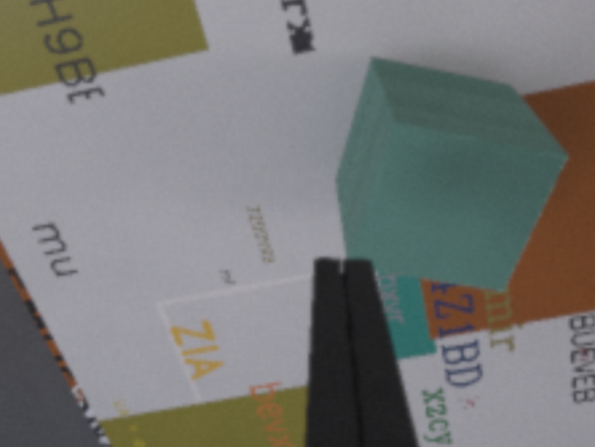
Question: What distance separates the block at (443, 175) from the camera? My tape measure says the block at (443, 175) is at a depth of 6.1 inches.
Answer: 6.1 inches

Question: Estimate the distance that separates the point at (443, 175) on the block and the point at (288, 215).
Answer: roughly 2.9 inches

